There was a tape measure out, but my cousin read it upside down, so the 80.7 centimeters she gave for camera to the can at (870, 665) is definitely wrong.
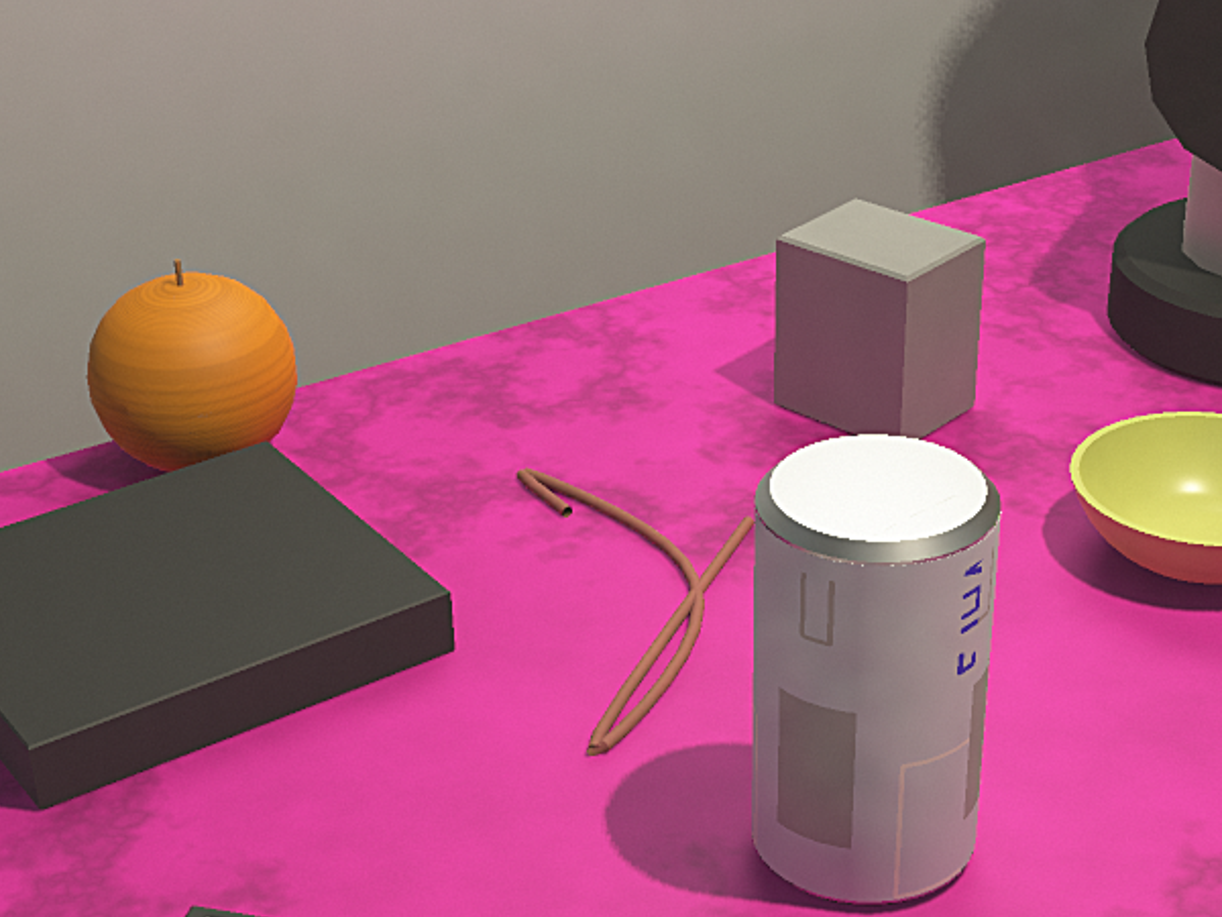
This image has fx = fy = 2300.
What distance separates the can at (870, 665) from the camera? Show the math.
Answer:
Physical size ≈ 6.3 cm
Opposite edges: (755, 661), (986, 679)
Size in the image = √((986 - 755)² + (679 - 661)²) = 232 px
Depth = focal length × physical size / size in the image = 2300 × 6.3 / 232 = 62.5 cm
